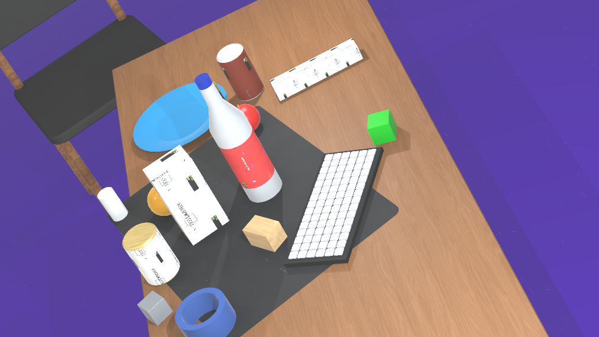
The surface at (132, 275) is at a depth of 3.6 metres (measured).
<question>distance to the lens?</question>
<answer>3.6 metres</answer>
